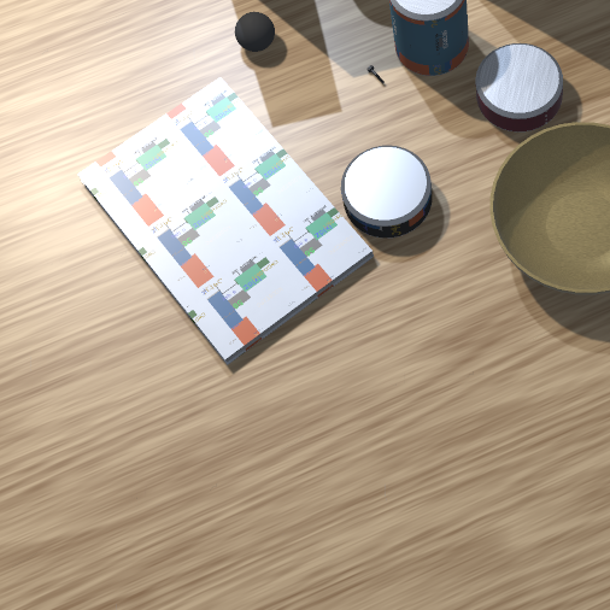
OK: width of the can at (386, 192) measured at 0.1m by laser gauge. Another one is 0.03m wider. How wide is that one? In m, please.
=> 0.13
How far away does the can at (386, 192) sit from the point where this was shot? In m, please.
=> 1.82
